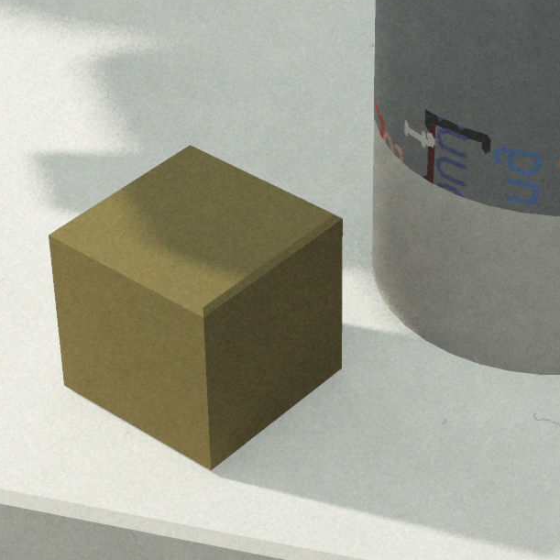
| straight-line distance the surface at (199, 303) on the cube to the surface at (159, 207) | 0.032 meters |
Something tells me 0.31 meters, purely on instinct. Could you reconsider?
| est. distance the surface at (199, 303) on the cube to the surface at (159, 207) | 0.032 meters |
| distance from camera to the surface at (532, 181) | 0.397 meters |
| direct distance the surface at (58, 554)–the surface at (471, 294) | 0.097 meters |
